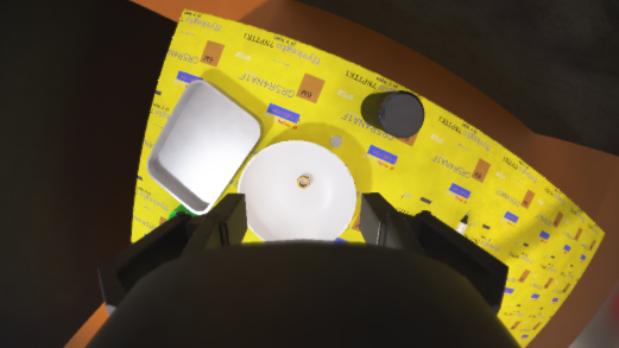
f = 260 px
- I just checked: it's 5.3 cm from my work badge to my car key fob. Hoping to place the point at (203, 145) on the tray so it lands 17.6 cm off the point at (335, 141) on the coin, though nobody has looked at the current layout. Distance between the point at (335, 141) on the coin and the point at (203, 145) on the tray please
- Estimated: 22 cm.
